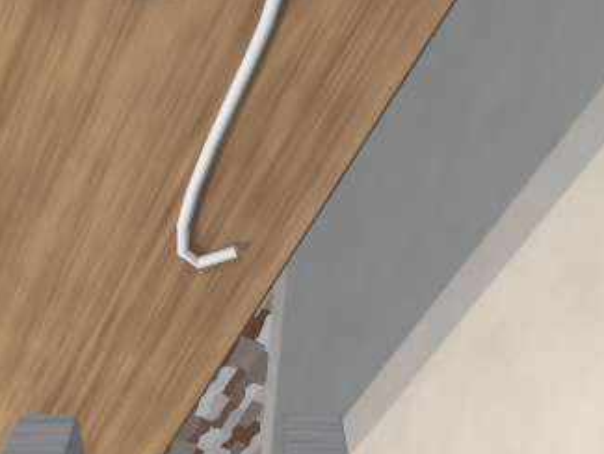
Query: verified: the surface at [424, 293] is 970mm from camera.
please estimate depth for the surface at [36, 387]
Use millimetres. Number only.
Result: 568
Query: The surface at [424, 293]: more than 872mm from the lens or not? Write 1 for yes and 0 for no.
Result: 1
